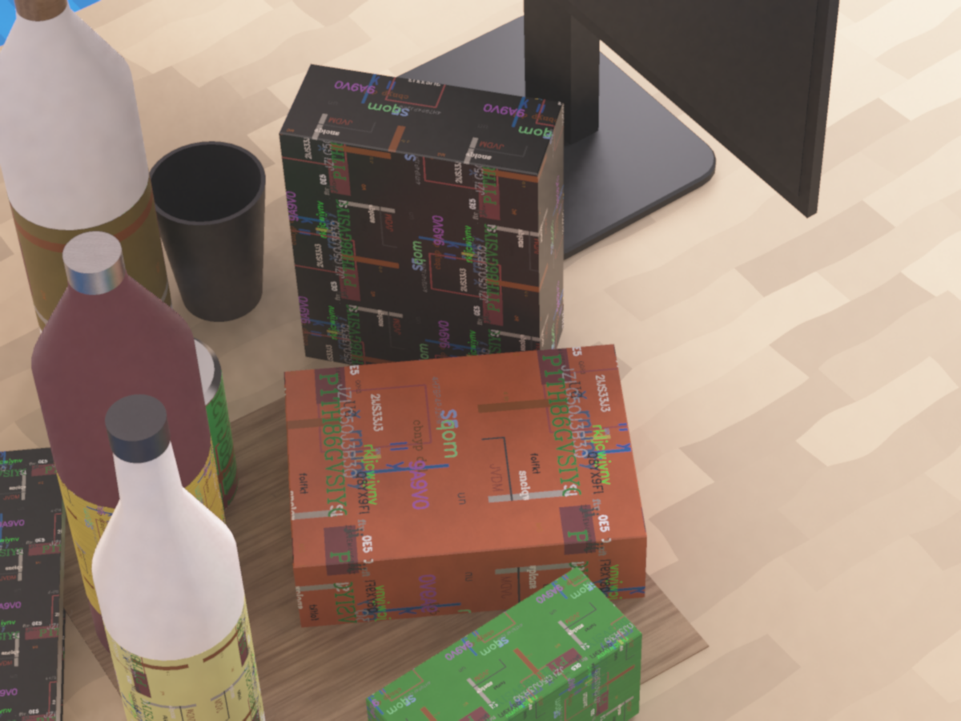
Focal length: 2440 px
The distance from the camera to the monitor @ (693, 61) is 1.52 metres.
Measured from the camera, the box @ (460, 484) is 1.47 metres away.
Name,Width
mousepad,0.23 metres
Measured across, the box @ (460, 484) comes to 0.21 metres.
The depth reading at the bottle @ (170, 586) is 1.24 metres.
